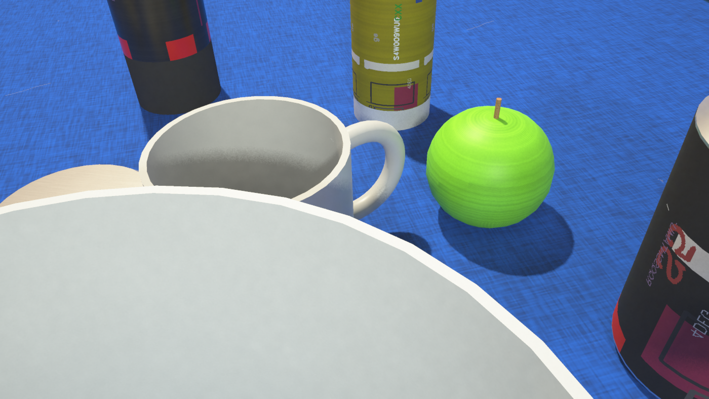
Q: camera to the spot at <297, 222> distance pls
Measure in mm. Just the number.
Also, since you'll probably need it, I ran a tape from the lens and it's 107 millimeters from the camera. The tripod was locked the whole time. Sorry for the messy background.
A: 107
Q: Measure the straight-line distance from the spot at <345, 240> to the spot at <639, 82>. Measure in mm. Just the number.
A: 277
